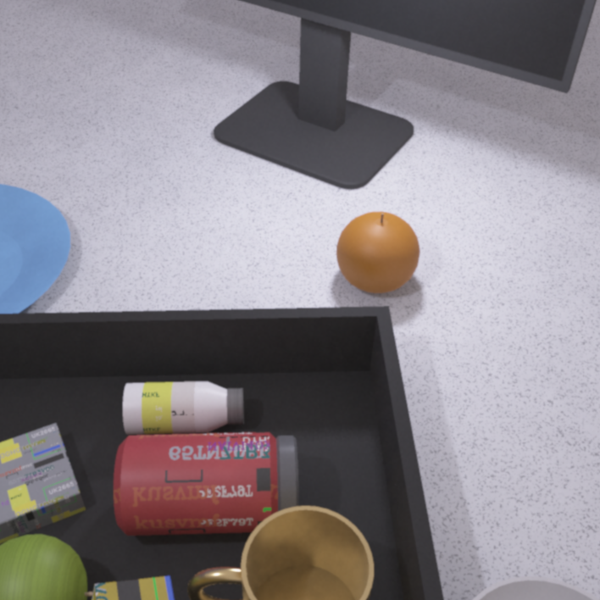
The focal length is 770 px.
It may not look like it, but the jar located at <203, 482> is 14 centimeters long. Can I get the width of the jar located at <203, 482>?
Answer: 7.6 centimeters wide.
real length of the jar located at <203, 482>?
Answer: 14 centimeters end to end.
